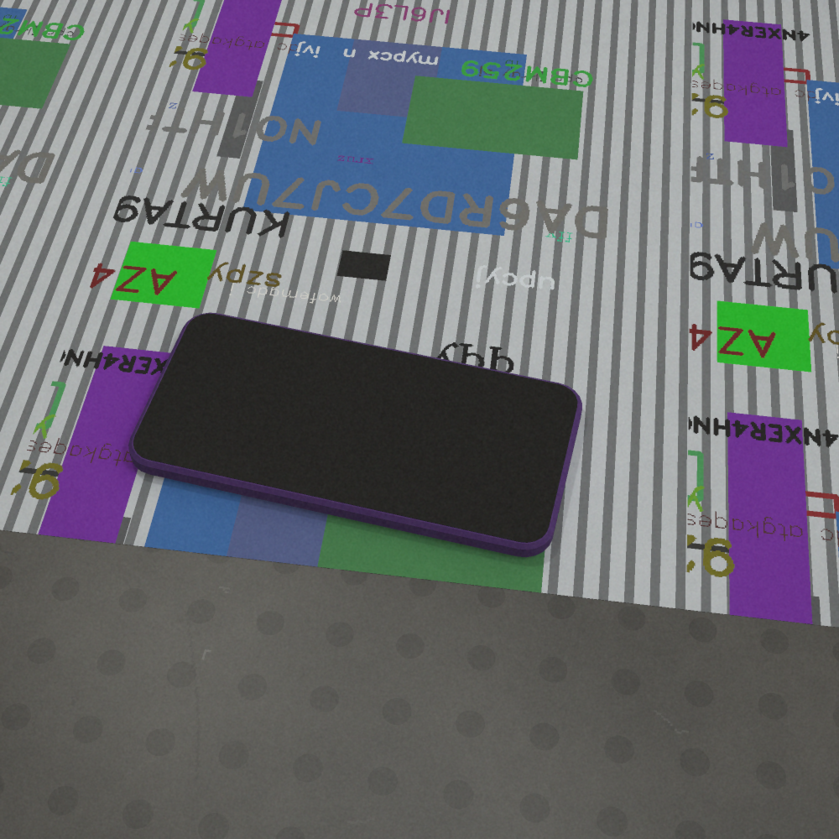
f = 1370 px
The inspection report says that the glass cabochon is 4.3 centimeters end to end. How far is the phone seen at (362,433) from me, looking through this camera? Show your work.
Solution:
Physical span ≈ 15.9 cm
Opposite edges: (155, 384), (566, 476)
Span in the image = √((566 − 155)² + (476 − 384)²) = 421 px
Depth = focal length × physical span / span in the image = 1370 × 15.9 / 421 = 51.7 cm
